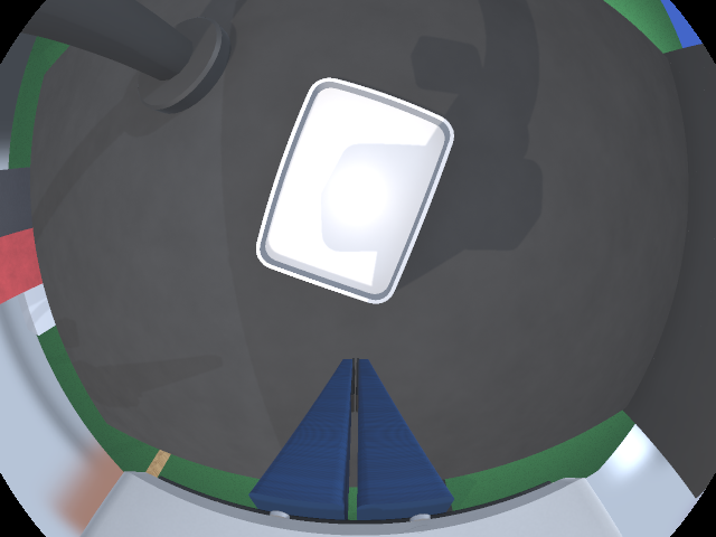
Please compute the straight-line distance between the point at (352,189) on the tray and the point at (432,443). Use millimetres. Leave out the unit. 283
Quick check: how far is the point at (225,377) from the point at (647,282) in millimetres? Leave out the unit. 537
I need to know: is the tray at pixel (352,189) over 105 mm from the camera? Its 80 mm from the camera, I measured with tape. No.
